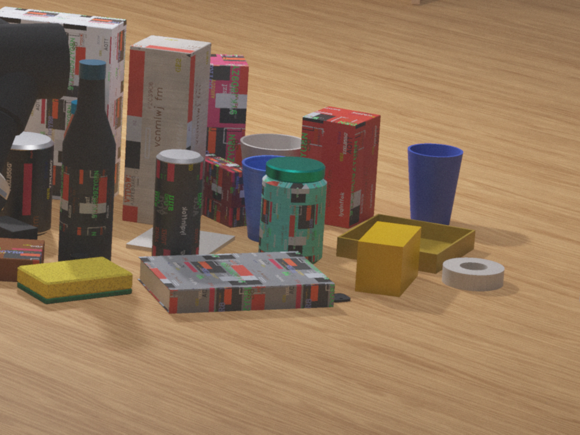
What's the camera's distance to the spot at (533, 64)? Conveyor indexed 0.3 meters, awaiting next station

4.43 meters

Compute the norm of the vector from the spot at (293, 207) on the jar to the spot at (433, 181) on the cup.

0.26 meters

